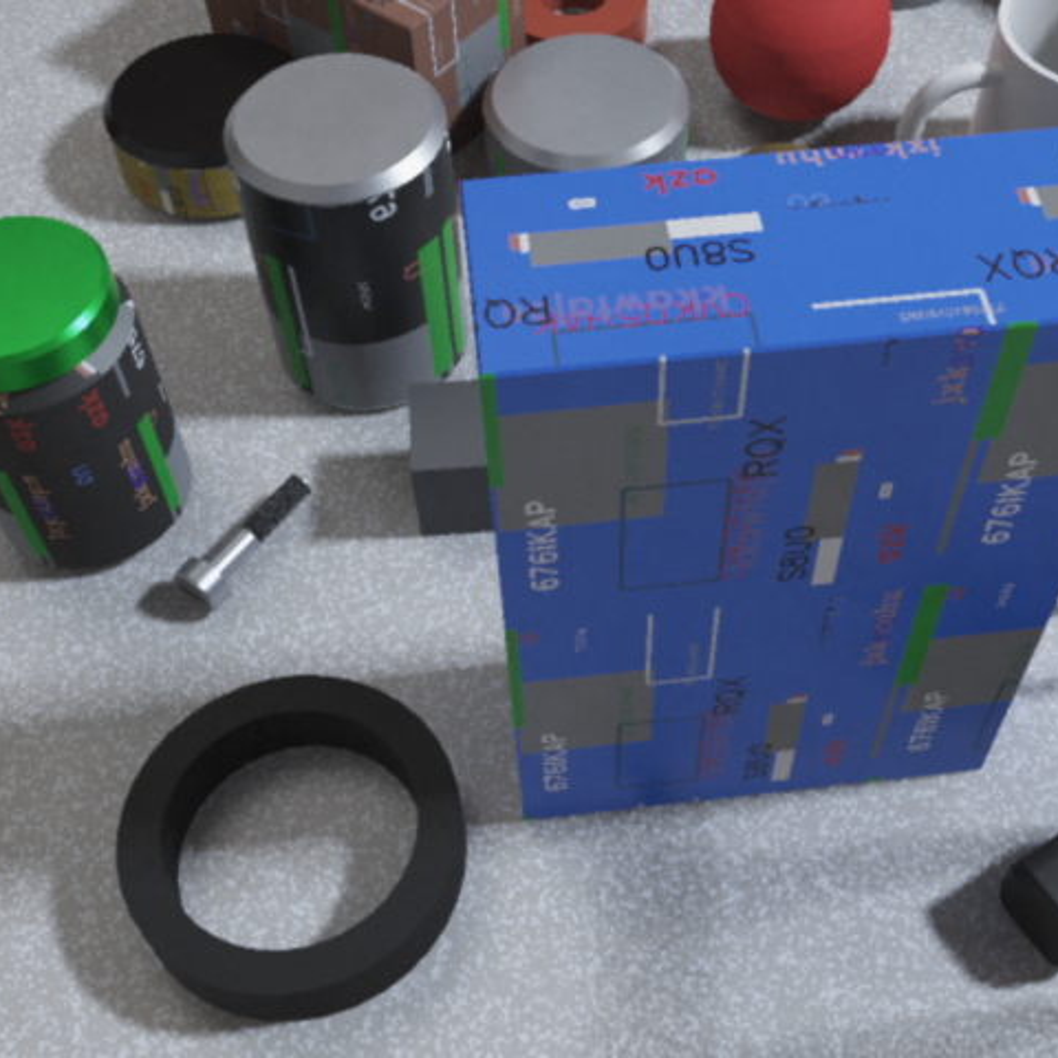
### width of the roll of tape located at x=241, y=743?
99 millimetres

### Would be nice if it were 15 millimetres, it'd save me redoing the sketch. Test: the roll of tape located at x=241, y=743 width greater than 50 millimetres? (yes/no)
yes

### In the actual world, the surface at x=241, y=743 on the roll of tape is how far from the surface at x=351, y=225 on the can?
169 millimetres

